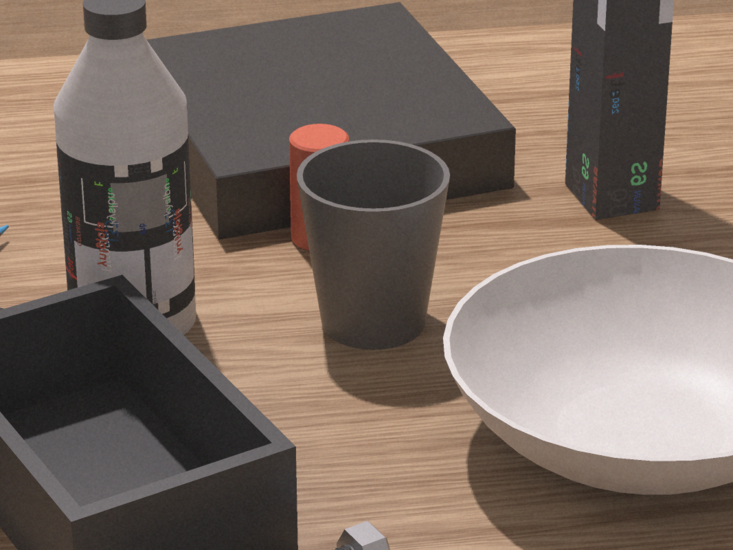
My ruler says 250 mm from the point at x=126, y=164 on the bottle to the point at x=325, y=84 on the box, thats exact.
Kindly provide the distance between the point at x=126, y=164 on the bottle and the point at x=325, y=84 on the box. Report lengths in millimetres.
250
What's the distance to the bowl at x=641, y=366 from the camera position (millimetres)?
1167
